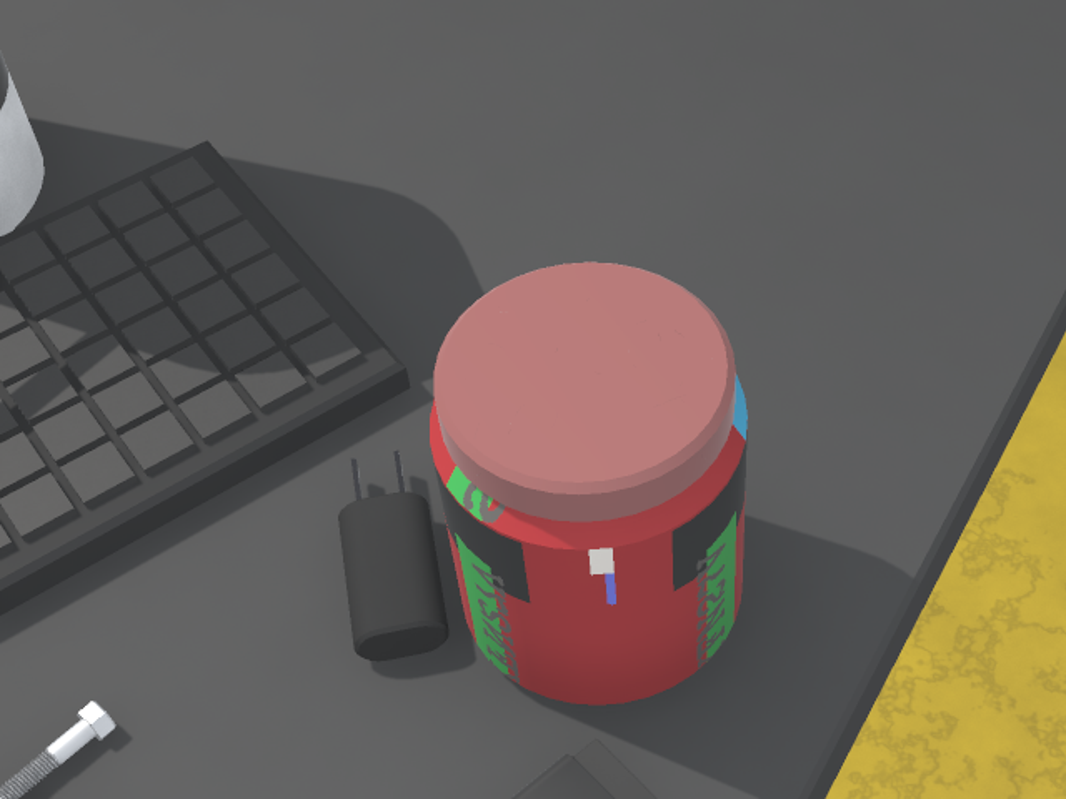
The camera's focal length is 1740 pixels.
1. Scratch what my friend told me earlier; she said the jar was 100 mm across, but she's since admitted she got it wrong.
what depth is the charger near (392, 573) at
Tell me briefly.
Maybe 484 mm.
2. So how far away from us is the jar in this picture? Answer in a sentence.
The camera is 399 mm from the jar.
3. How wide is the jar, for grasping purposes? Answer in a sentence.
It measures about 76 mm.
